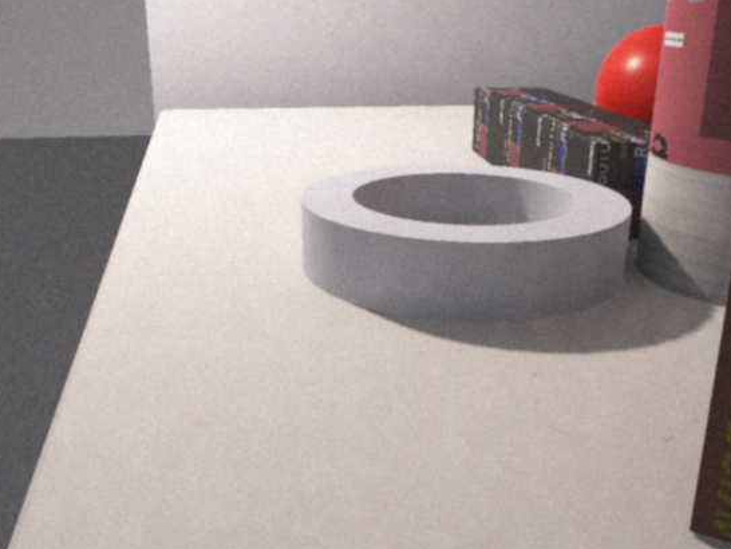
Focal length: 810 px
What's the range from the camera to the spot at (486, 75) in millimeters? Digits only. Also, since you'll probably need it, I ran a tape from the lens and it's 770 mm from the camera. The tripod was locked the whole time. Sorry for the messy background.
770
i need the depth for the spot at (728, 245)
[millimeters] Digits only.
238
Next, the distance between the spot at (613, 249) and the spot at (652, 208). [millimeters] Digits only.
29
